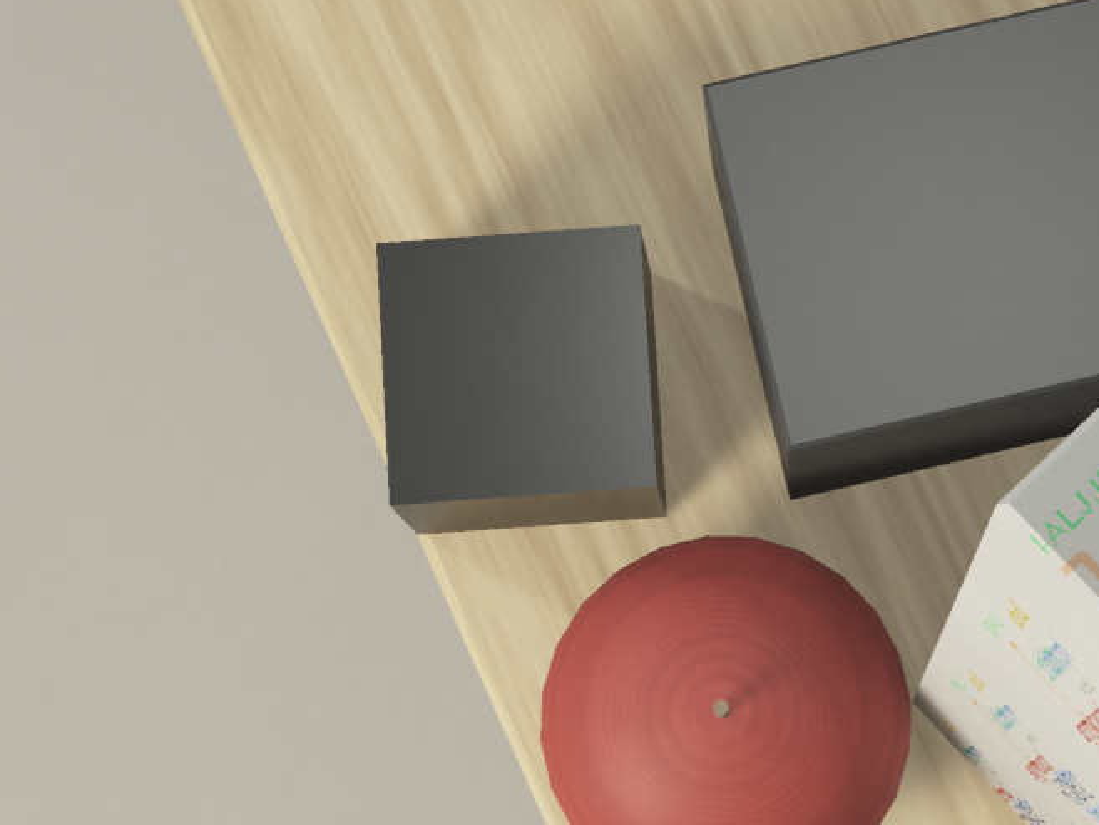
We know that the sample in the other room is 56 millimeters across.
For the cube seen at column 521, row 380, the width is 47 millimeters.
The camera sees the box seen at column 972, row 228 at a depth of 603 millimeters.
